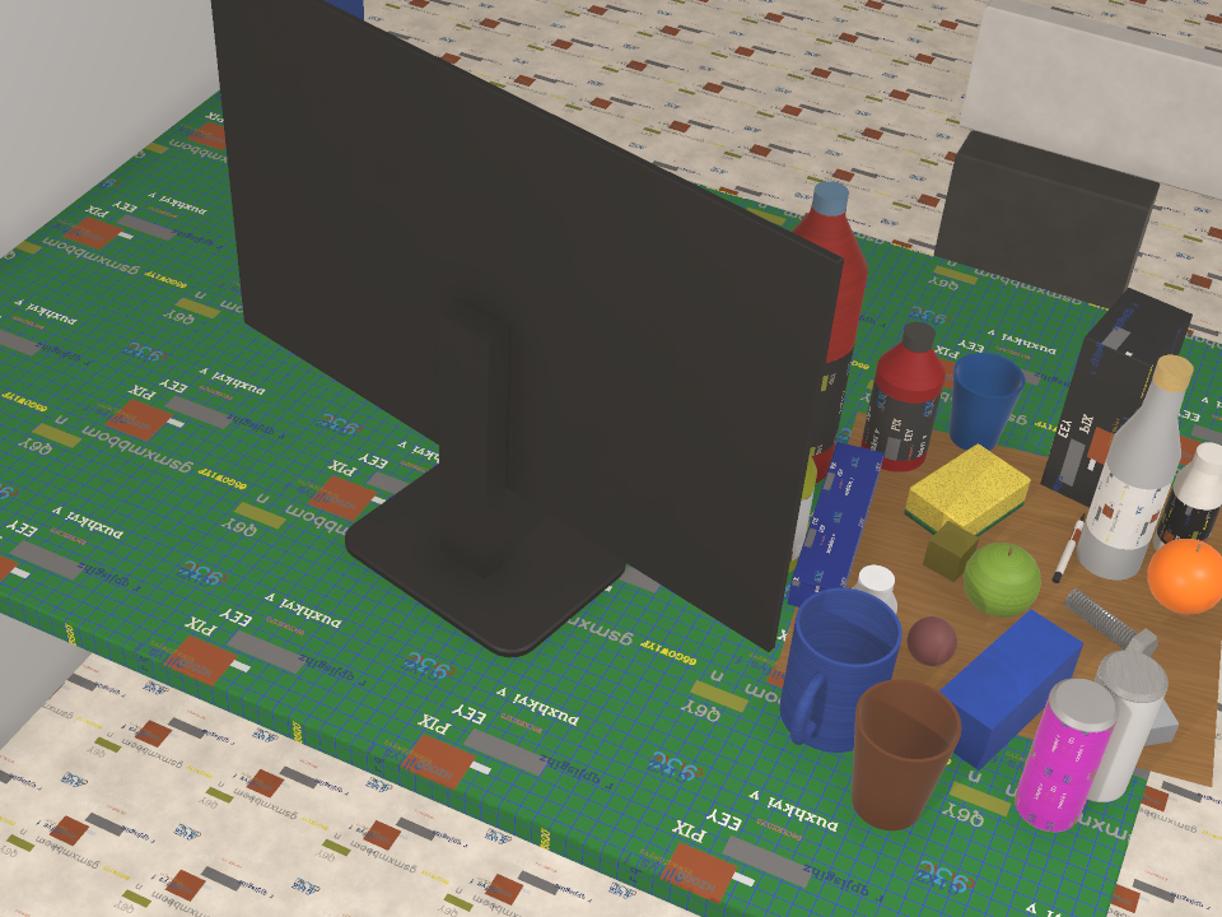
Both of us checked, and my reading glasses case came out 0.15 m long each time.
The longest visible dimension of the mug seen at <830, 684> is 0.14 m.
